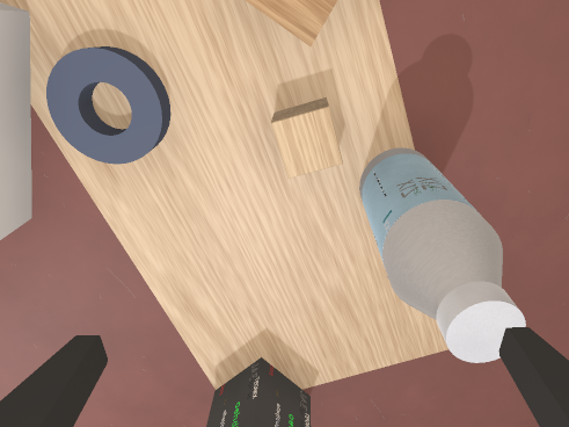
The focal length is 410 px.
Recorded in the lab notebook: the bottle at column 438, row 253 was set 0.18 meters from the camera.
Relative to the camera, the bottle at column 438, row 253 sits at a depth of 0.18 meters.
